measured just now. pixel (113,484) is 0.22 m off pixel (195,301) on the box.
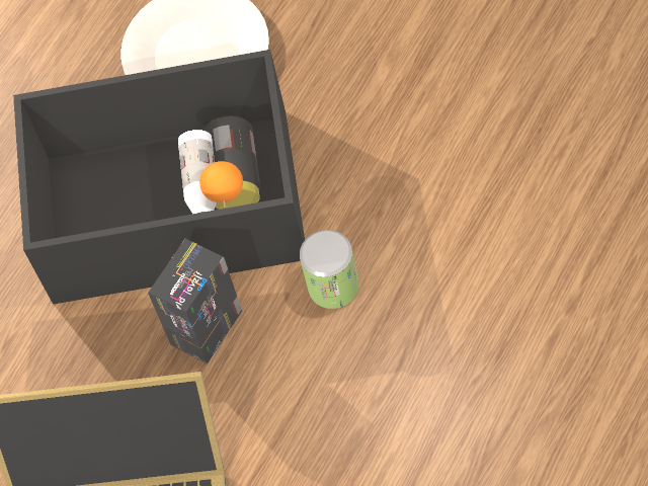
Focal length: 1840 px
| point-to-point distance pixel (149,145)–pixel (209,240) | 0.21 m |
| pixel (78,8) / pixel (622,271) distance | 0.76 m |
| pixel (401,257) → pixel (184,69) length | 0.32 m |
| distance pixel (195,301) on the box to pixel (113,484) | 0.22 m |
